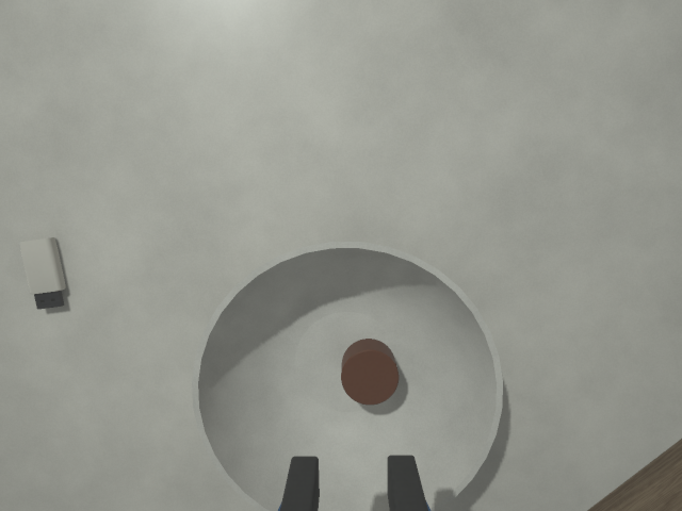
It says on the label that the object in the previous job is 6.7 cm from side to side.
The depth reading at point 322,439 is 26 cm.
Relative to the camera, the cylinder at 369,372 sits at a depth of 24 cm.
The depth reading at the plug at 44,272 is 25 cm.
